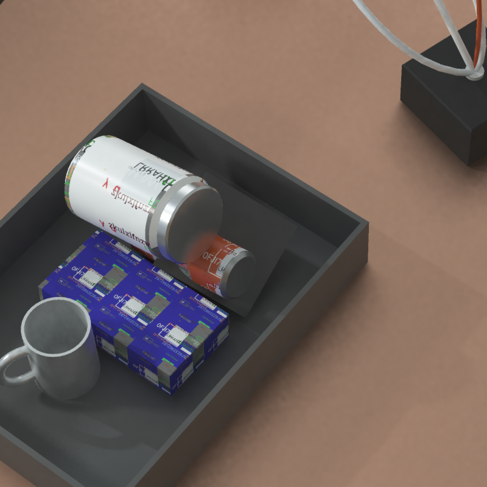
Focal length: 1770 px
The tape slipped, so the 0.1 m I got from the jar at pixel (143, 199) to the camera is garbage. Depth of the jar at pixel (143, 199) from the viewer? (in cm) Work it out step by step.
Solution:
Real size ≈ 8.7 cm
Edge pixels: (123, 239), (163, 160)
Size in pixels = sqrt((163 - 123)^2 + (239 - 160)^2) = 89 px
Depth = focal length * real size / size in pixels = 1770 * 8.7 / 89 = 173.0 cm
